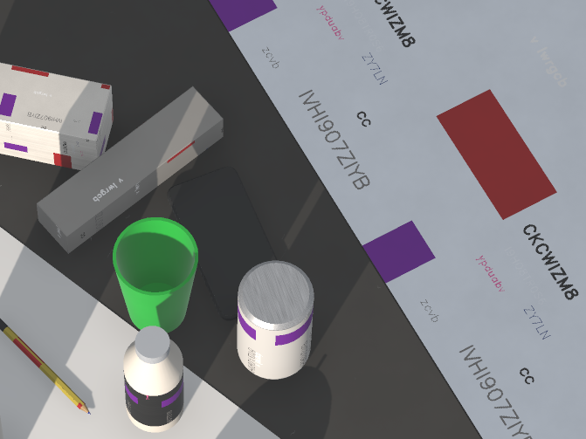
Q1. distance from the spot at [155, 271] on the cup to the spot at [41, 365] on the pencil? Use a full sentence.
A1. Taking depth into account, the spot at [155, 271] on the cup and the spot at [41, 365] on the pencil are 0.4 ft apart.

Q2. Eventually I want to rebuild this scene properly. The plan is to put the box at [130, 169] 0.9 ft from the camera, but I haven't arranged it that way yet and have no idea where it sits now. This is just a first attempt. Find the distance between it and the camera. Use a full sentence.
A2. In camera coordinates, the box at [130, 169] has a depth of 10.5 ft.

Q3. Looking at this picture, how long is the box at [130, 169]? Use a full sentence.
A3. The overall length of the box at [130, 169] works out to 0.6 ft.

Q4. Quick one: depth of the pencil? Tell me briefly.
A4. The camera is separated from the pencil by 10.4 ft.

